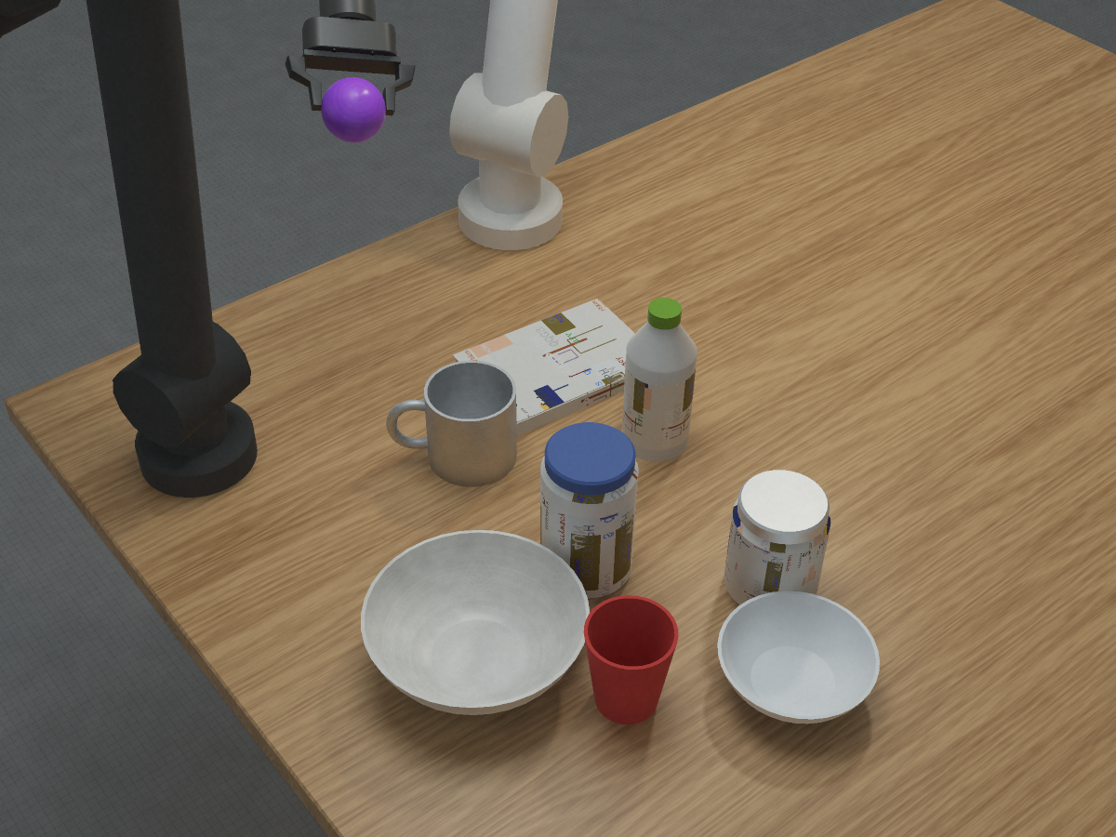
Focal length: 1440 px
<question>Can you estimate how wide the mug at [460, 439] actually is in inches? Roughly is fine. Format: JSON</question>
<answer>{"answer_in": 4}</answer>
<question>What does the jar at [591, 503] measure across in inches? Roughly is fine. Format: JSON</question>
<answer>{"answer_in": 3}</answer>
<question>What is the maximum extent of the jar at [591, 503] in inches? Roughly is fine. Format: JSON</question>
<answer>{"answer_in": 6}</answer>
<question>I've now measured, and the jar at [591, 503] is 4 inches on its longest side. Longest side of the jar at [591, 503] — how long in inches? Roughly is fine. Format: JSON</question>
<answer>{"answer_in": 4}</answer>
